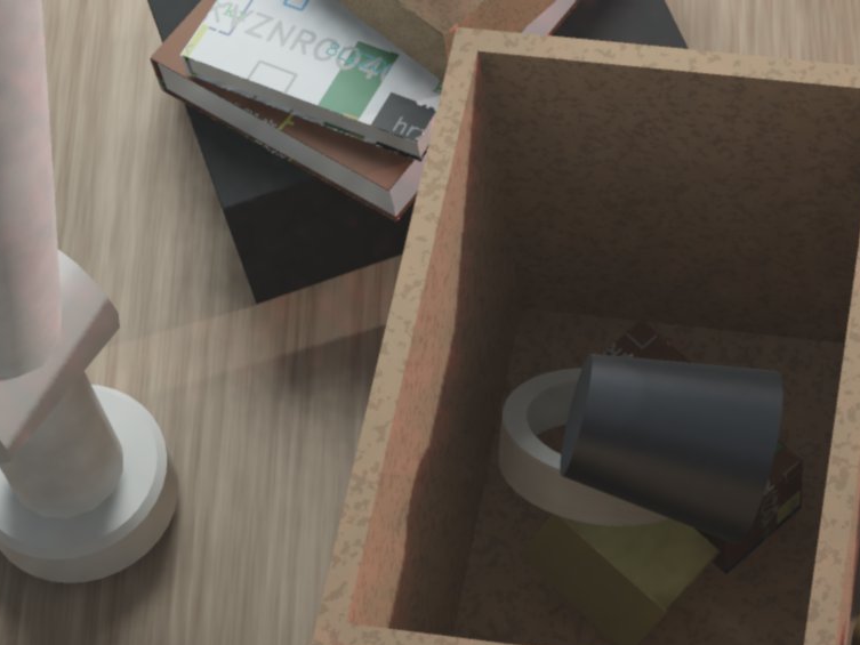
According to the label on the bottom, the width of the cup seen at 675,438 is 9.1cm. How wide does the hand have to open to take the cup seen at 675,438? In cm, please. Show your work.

Actual size = 9.1 cm (from the question)
There's nothing to calculate: the width is 9.1 cm.
